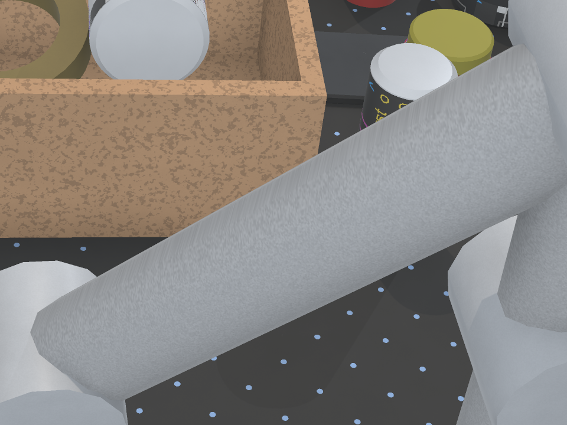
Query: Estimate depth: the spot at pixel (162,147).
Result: 87.4 centimetres
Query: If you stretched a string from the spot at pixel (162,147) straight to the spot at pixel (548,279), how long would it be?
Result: 33.5 centimetres
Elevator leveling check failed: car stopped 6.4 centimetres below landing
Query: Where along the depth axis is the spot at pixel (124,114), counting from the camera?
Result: 85.2 centimetres
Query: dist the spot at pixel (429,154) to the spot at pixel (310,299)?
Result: 9.8 centimetres
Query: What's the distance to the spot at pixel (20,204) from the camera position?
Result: 89.5 centimetres
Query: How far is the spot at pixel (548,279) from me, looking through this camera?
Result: 60.2 centimetres
